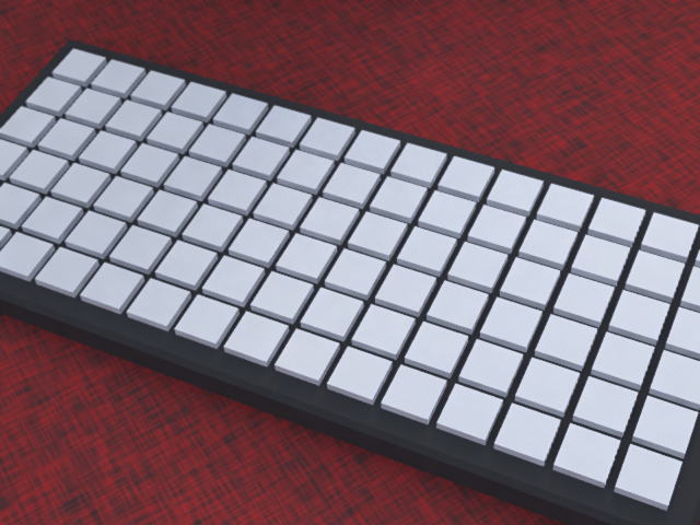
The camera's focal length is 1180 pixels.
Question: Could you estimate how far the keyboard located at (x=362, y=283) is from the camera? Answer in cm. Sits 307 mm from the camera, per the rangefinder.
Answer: The camera is 30.7 centimetres from the keyboard located at (x=362, y=283).

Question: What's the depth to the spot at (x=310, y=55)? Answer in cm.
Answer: 38.7 centimetres from the camera.

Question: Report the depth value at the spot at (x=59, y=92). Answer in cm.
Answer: 36.2 centimetres from the camera.

